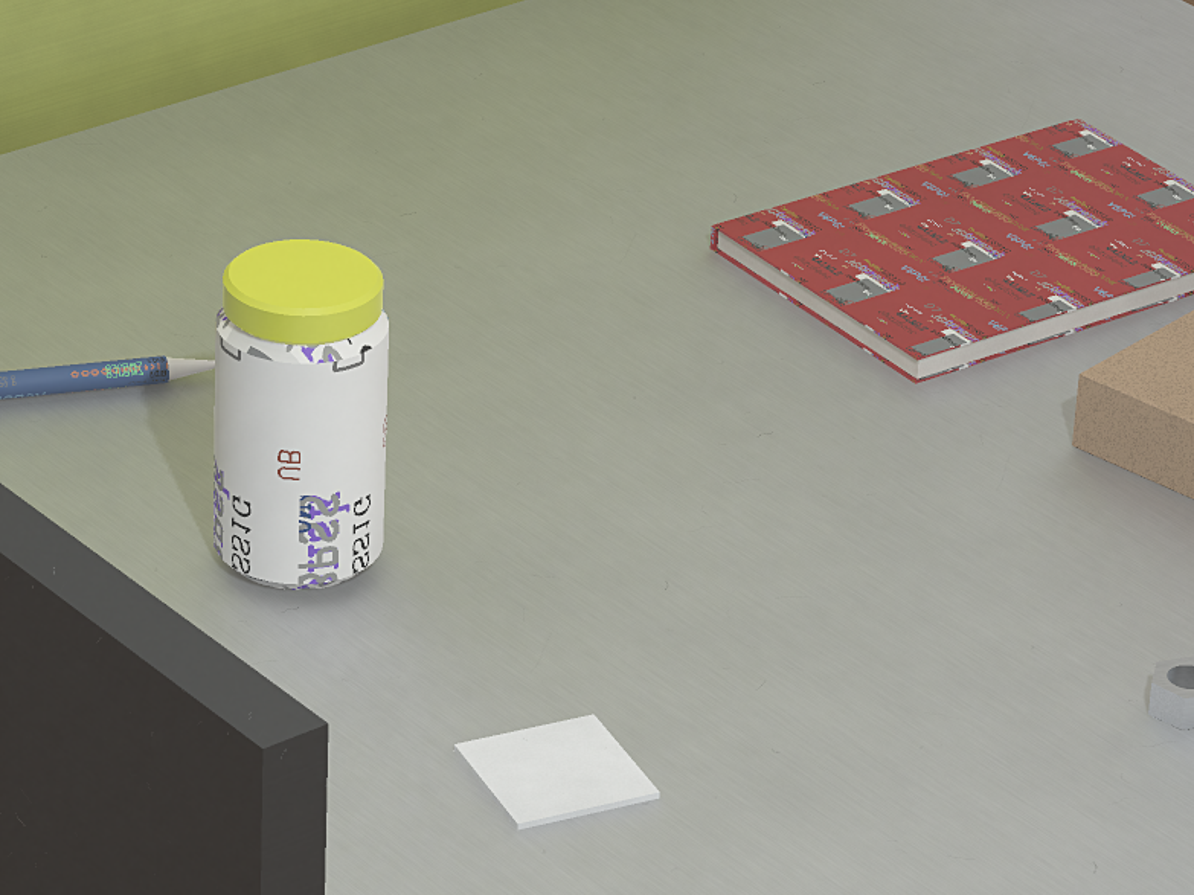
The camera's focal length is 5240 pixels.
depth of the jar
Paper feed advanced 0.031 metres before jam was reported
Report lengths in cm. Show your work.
True size ≈ 6.2 cm
Opposite edges: (216, 413), (386, 415)
Apparent size = √((386 − 216)² + (415 − 413)²) = 170 px
Depth = focal length × true size / apparent size = 5240 × 6.2 / 170 = 191.1 cm
